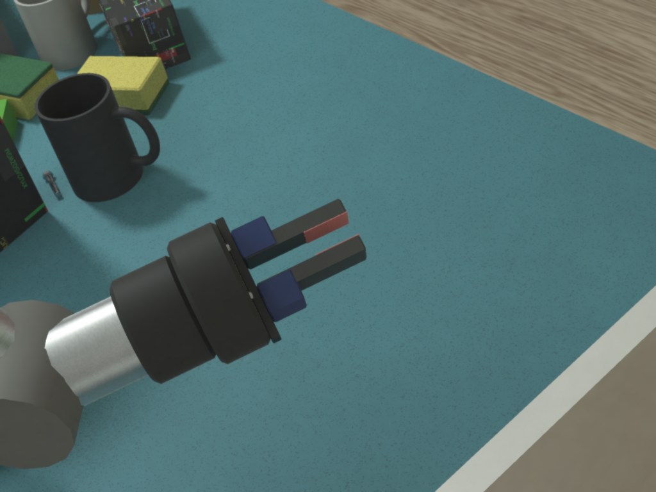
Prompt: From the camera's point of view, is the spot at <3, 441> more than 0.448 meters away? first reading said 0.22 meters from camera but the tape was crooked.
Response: yes

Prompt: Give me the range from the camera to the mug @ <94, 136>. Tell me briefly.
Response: The mug @ <94, 136> sits about 0.975 meters away.

